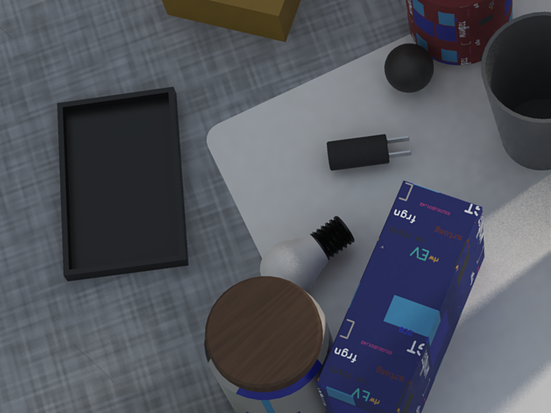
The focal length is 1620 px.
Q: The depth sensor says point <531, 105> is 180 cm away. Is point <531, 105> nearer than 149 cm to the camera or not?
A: No.
